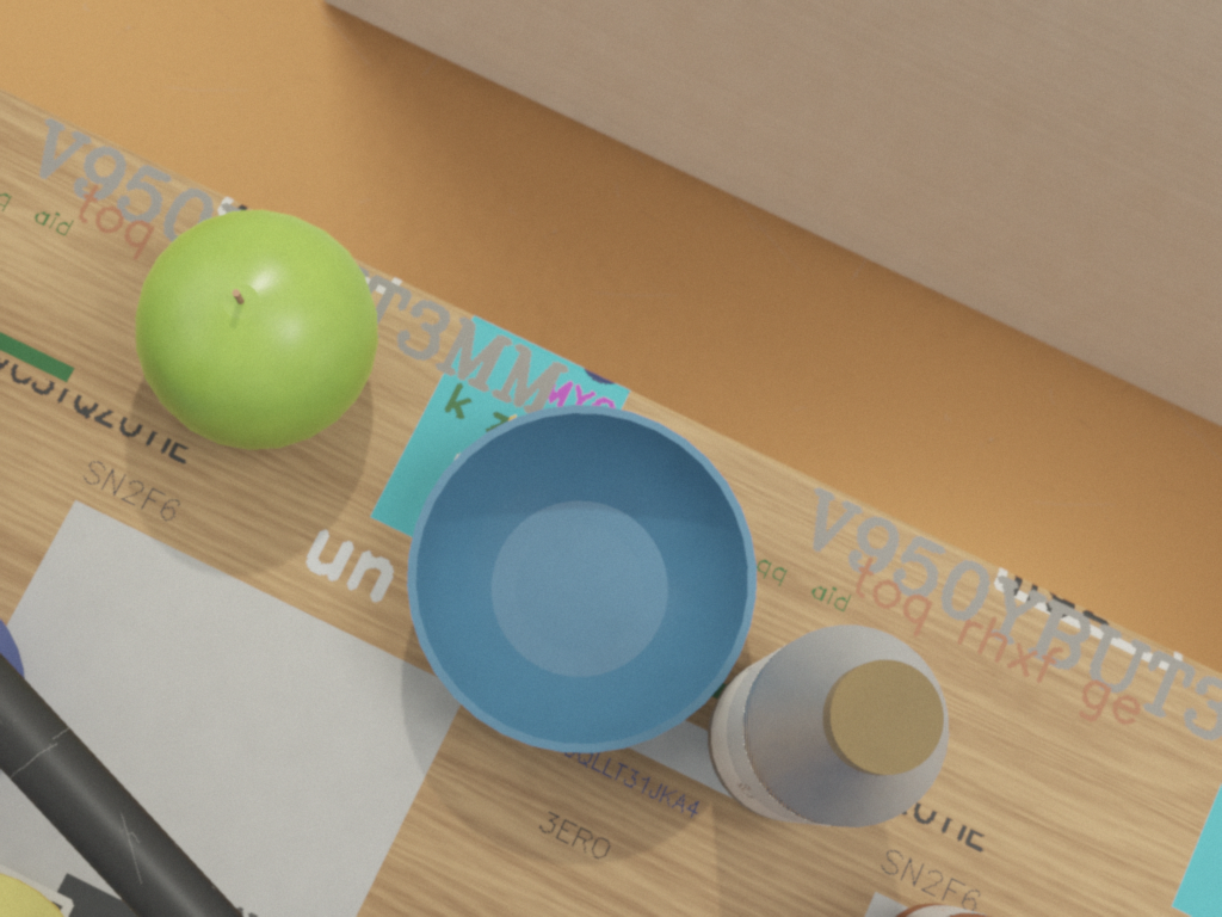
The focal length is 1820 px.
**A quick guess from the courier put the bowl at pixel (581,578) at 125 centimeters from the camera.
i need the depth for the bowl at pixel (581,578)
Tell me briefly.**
66.5 centimeters or so.

